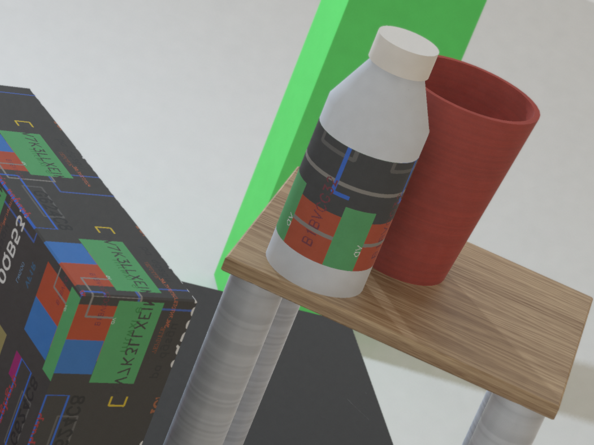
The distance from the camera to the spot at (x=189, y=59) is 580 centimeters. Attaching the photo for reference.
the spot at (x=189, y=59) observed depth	580 centimeters
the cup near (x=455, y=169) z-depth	130.7 centimeters
